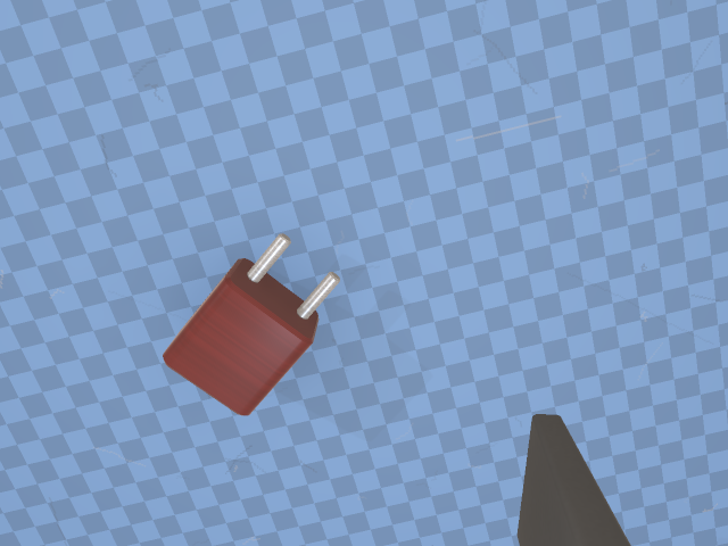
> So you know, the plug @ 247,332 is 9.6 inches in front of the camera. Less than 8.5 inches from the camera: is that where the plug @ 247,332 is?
No.
